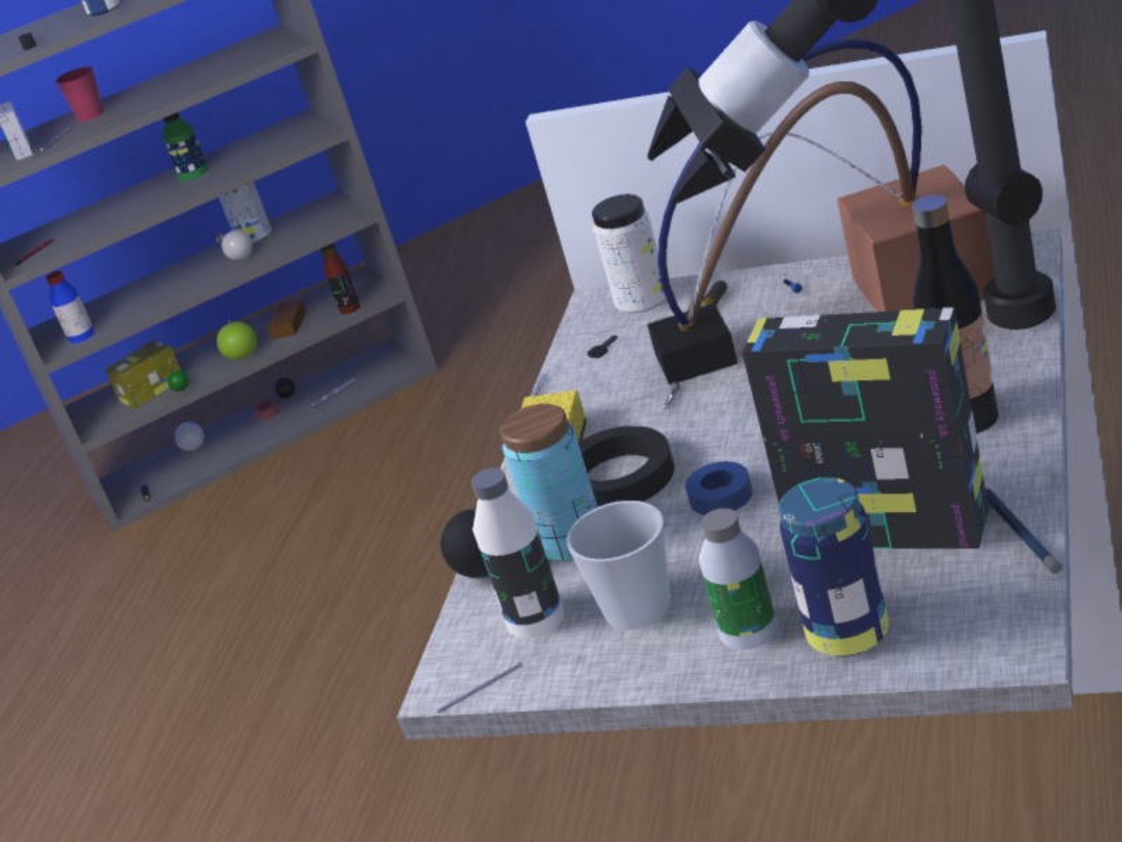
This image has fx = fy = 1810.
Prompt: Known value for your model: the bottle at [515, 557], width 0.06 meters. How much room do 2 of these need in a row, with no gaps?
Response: 0.12 meters.

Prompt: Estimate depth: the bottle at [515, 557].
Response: Approx. 1.79 meters.

